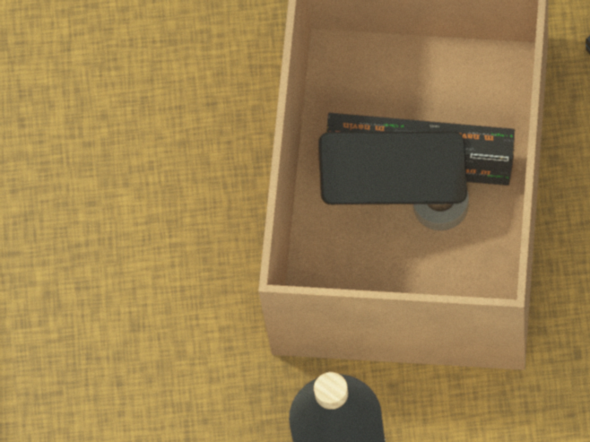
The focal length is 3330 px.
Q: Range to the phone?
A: 340cm.
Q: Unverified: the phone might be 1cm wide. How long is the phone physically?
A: 15cm.
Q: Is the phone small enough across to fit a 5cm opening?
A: No.
